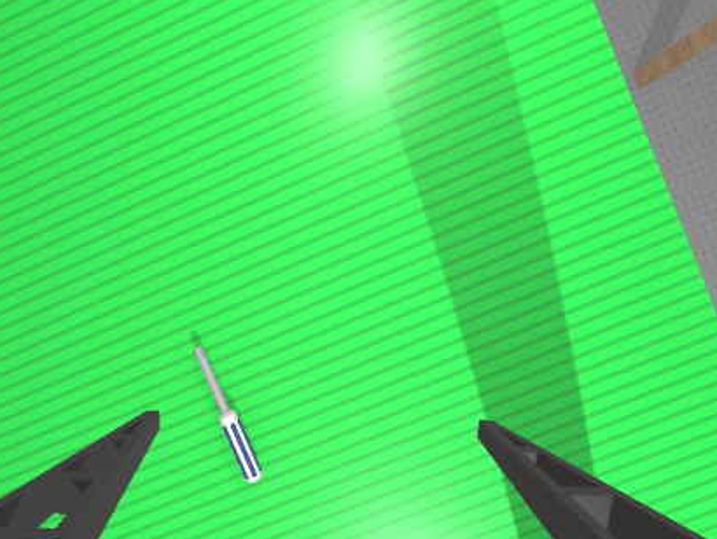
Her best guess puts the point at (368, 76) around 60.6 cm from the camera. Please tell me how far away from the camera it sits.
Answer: 34.8 cm
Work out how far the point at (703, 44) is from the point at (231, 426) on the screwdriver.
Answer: 147.5 cm
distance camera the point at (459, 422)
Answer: 33.7 cm
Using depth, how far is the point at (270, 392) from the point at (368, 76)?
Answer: 27.5 cm
